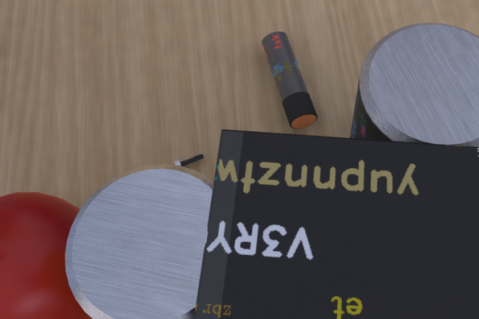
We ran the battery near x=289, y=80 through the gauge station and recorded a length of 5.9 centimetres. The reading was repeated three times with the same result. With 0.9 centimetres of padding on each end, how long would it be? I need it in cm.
7.7 centimetres
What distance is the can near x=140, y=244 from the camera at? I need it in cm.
About 24.2 centimetres
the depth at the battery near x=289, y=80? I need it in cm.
About 37 centimetres
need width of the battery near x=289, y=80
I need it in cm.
About 1.5 centimetres
